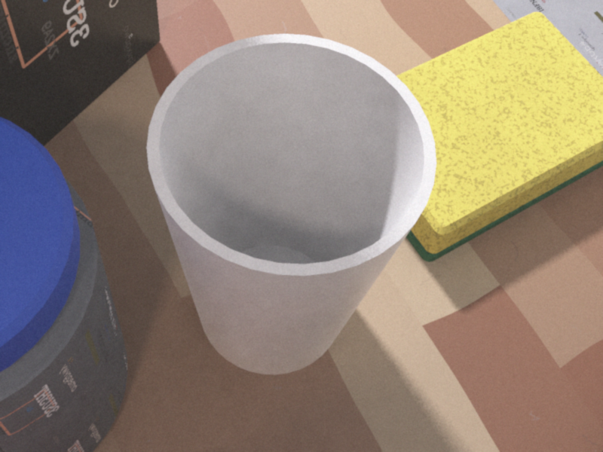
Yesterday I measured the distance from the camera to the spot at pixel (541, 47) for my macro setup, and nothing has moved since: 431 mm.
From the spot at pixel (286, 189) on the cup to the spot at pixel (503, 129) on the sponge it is 117 mm.
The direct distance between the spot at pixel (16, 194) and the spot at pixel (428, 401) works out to 203 mm.
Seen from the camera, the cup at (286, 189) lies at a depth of 358 mm.
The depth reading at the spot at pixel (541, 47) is 431 mm.
